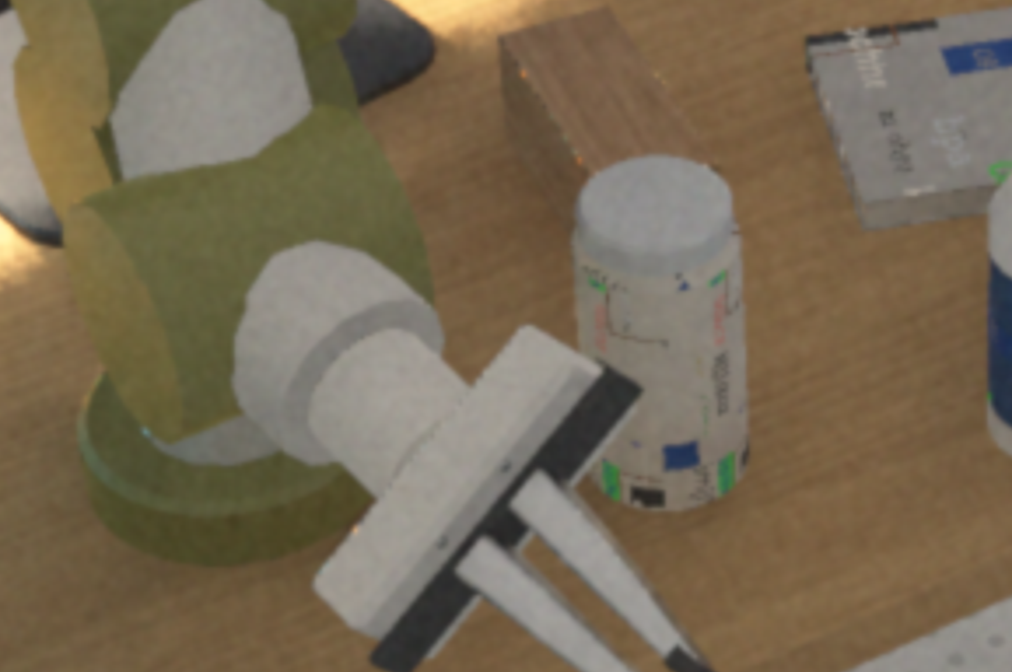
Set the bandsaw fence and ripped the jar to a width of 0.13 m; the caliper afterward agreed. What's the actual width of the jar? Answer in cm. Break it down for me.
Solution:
True size ≈ 13.0 cm (given)
No estimate is needed, so the answer is 13.0 cm.
